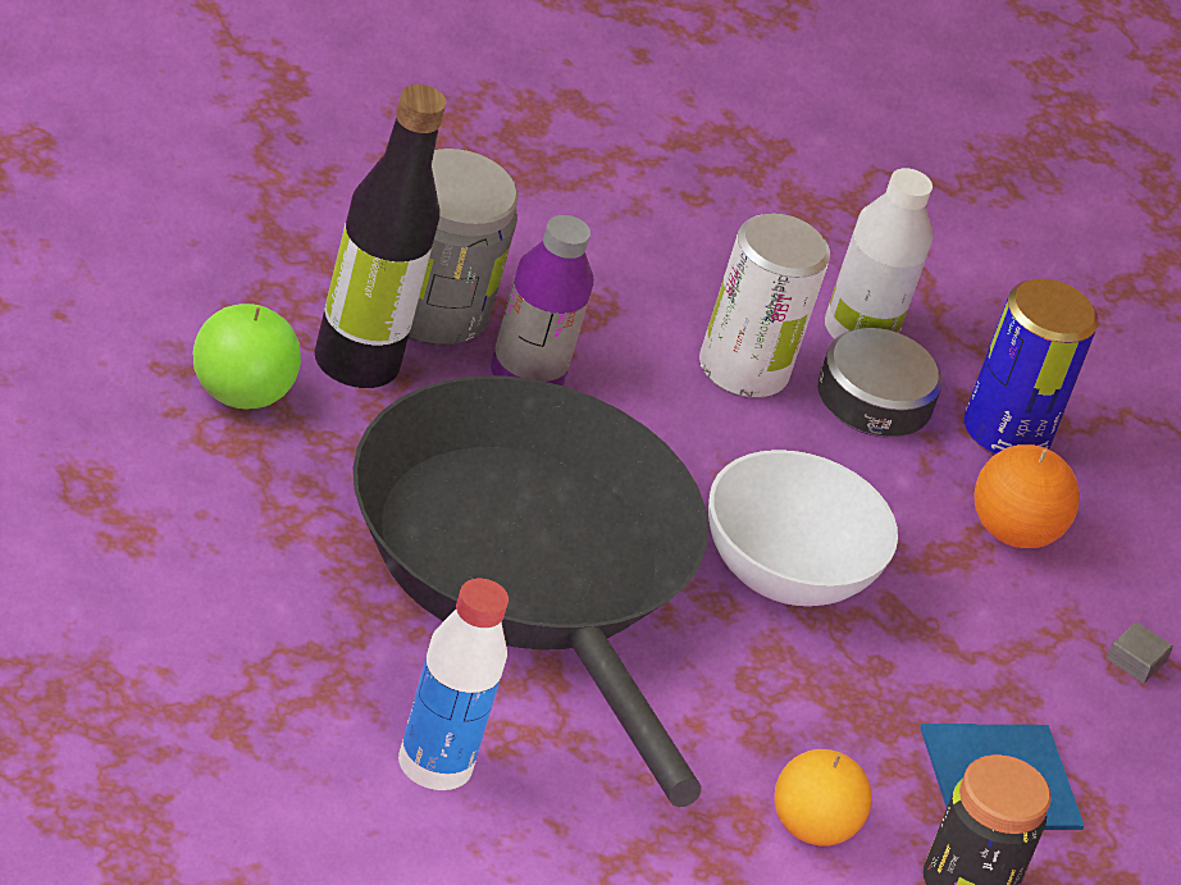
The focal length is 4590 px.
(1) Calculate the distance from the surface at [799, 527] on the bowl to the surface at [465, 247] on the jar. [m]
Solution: about 0.3m
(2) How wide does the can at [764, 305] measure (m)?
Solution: about 0.06m
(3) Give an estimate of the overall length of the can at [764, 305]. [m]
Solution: about 0.13m
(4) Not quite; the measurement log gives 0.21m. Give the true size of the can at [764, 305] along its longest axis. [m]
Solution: 0.21m
